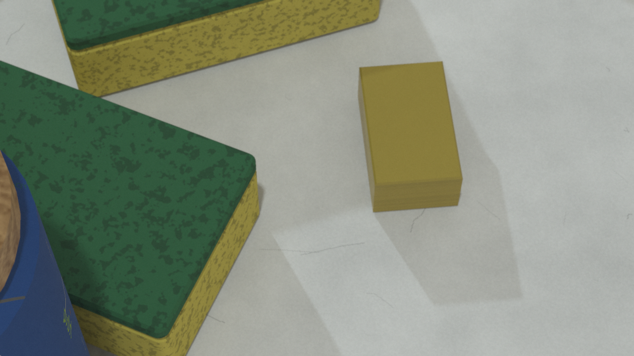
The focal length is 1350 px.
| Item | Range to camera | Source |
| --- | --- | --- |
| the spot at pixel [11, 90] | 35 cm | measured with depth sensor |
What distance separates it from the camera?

35 cm.

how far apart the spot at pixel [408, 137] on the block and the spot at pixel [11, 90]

10.5 cm.

